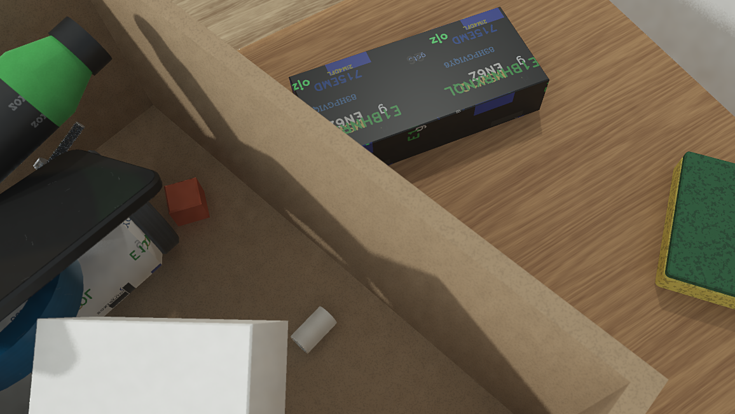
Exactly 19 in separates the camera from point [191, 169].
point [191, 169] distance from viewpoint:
19 in
